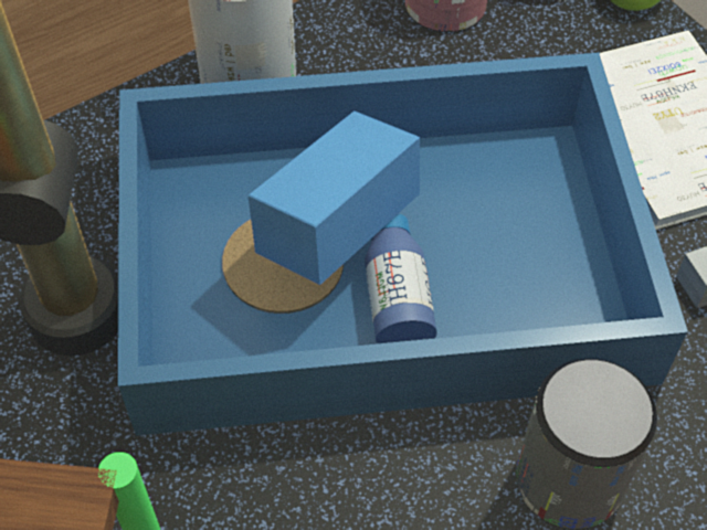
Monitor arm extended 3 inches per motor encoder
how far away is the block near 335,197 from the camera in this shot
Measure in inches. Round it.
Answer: 31 inches.
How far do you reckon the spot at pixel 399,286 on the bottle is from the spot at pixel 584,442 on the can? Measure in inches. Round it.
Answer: 8 inches.
